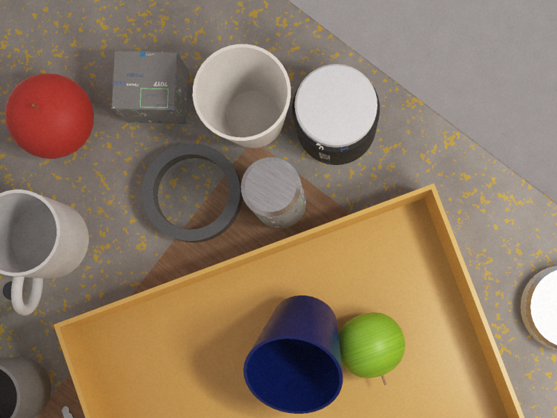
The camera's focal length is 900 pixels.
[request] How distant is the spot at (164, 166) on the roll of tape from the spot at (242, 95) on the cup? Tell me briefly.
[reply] The distance is about 10.9cm.
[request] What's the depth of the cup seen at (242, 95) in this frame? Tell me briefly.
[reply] 92.6cm from the camera.
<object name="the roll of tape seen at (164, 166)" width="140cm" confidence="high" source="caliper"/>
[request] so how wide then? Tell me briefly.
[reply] I think there's been a mix-up: it looks like 10.1cm, not 140cm.
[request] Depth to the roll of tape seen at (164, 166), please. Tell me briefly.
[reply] Looks like 90.2cm.
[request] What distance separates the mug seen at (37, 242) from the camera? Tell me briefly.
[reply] The depth is 91.4cm.
